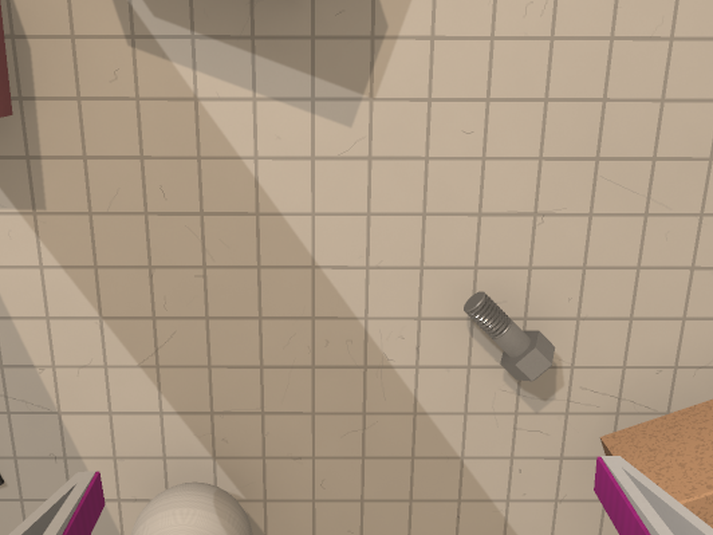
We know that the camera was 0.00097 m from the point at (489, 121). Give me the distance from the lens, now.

That 0.00097 m doesn't fit this picture. I'd estimate 0.29 m.

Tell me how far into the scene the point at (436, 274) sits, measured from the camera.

Close to 0.307 m.

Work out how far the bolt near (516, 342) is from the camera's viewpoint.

Roughly 0.302 m.

